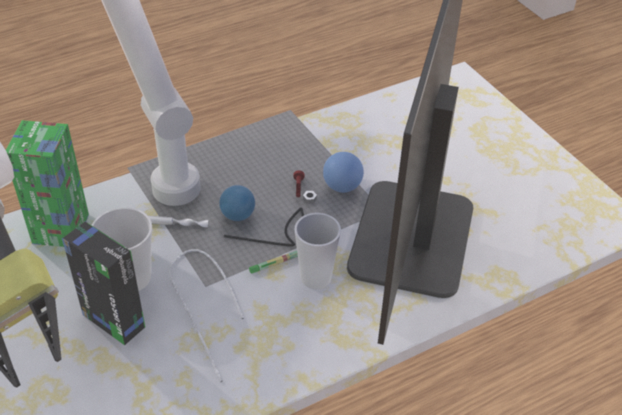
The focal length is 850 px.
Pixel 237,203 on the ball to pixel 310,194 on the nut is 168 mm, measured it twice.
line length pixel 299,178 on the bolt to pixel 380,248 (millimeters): 239
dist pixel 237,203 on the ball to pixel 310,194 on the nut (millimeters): 168
